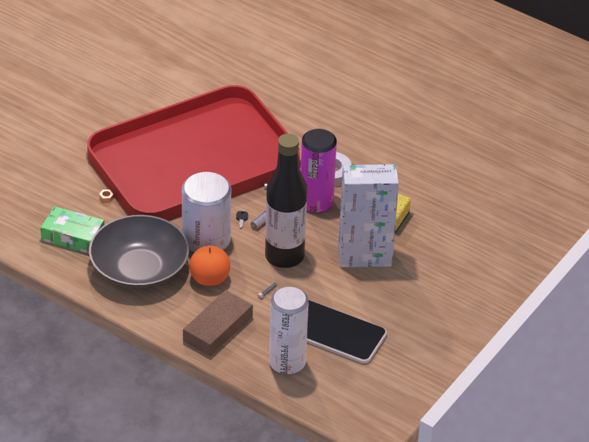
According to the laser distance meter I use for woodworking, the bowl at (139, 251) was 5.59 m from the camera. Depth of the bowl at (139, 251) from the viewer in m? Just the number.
5.59
